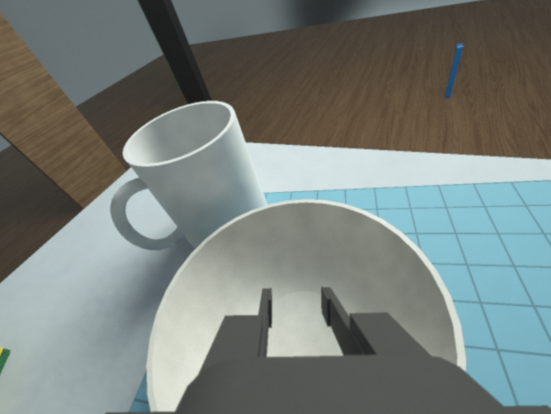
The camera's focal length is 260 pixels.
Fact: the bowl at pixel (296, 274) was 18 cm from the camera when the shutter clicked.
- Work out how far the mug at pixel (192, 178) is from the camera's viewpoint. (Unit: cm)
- It's 16 cm away.
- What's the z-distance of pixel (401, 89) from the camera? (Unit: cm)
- 183 cm from the camera.
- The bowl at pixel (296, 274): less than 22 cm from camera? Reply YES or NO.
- YES
